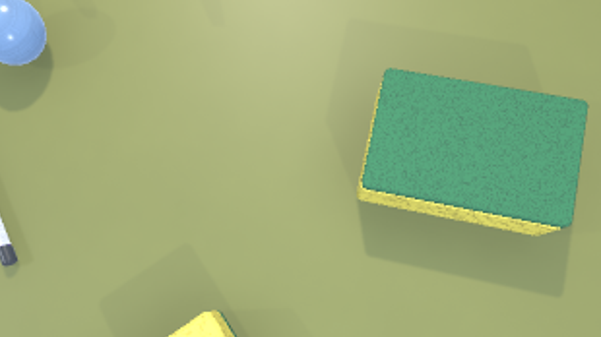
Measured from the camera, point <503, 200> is 25 cm away.
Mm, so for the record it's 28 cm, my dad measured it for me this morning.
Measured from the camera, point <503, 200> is 28 cm away.
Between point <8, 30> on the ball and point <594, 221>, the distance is 41 cm.
